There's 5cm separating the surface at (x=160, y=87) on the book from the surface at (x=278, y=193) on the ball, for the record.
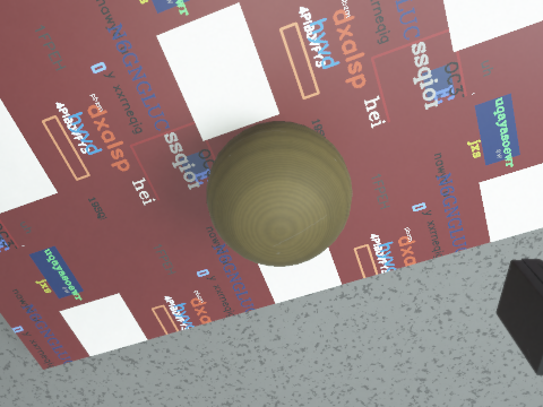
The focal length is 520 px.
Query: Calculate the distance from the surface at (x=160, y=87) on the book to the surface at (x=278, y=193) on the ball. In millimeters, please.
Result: 50 mm
